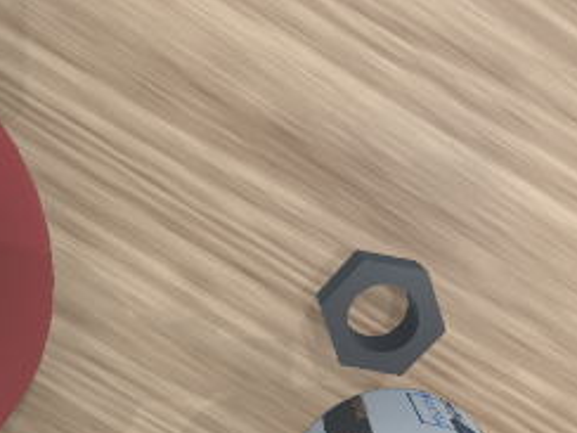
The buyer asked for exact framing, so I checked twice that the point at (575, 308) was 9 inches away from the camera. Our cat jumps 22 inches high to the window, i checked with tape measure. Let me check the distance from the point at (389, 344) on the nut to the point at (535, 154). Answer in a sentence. From the point at (389, 344) on the nut to the point at (535, 154) it is 3 inches.
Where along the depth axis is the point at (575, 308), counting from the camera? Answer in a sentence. The point at (575, 308) sits 9 inches from the camera.
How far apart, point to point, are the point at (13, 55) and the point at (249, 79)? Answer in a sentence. The 3D distance between the point at (13, 55) and the point at (249, 79) comes to 3 inches.
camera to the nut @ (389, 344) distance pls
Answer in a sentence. The camera is separated from the nut @ (389, 344) by 9 inches.
